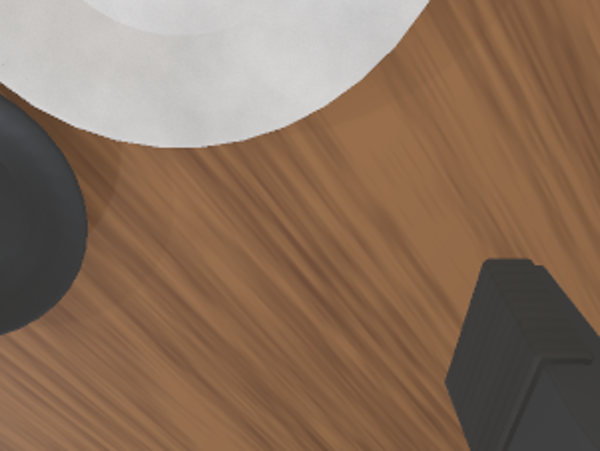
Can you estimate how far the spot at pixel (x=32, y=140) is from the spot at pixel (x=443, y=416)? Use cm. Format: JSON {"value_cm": 34.5}
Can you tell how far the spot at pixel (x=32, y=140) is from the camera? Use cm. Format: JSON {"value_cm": 31.3}
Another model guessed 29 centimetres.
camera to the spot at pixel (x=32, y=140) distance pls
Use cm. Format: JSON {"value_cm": 31.3}
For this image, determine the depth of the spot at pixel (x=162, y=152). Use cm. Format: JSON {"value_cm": 34.6}
